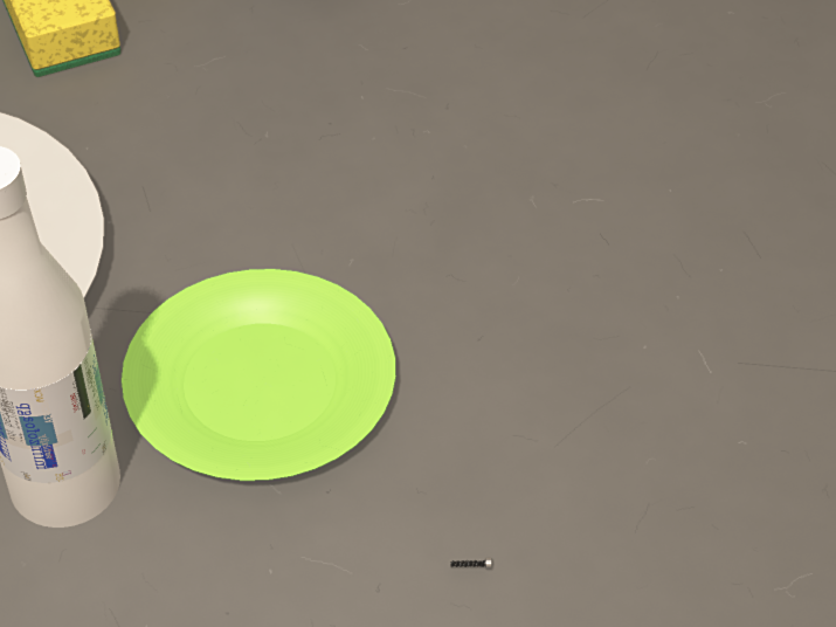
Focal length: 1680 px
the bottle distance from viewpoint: 78.5 centimeters
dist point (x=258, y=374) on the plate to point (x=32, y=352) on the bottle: 19.2 centimeters
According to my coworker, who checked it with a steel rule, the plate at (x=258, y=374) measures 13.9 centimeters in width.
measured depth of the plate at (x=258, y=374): 87.1 centimeters
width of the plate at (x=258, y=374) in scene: 13.9 centimeters
